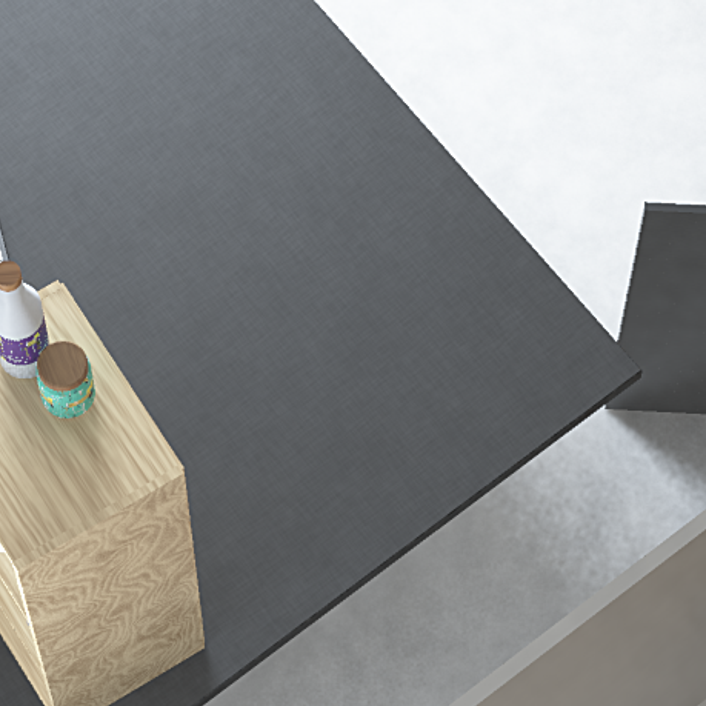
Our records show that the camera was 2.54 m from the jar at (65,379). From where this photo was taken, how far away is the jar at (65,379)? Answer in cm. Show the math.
Distance = 254.0 cm (from the question)
No estimate is needed, so the answer is 254.0 cm.
